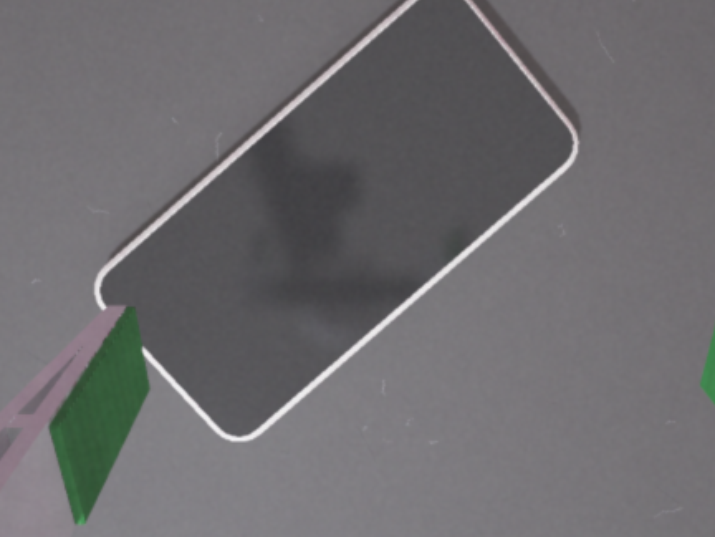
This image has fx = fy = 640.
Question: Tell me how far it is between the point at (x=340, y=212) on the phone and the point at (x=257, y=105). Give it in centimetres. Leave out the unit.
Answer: 4.5

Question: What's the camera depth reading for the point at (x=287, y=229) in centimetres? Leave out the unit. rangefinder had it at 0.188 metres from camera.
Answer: 18.8

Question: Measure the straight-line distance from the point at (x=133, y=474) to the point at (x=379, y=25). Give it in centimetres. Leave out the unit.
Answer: 15.7

